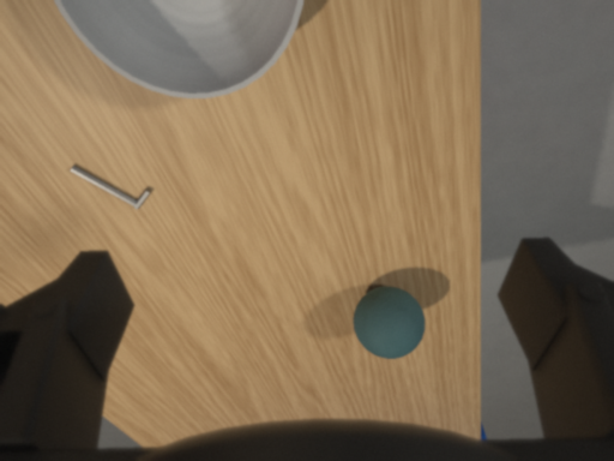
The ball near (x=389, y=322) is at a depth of 36.3 centimetres.
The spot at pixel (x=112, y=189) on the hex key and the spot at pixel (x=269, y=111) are 14.2 centimetres apart.
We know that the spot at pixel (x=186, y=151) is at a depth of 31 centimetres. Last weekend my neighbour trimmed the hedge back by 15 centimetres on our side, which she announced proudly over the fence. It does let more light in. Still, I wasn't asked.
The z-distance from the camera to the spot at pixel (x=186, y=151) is 31 centimetres.
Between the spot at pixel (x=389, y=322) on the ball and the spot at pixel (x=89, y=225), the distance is 27 centimetres.
